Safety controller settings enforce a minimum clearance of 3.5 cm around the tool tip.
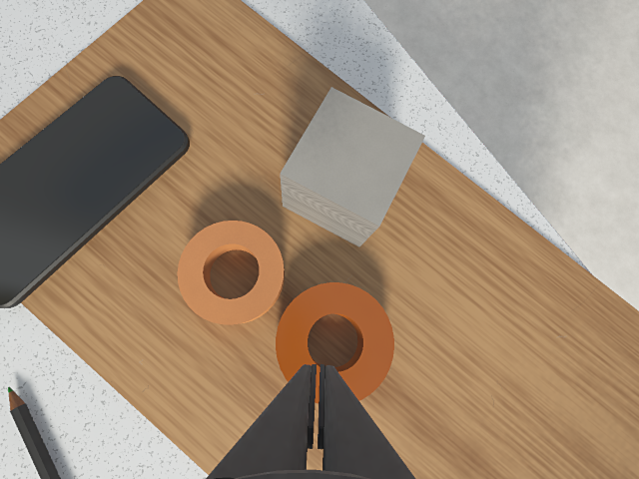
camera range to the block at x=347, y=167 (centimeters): 19.2
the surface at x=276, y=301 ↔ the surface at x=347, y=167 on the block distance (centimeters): 9.5
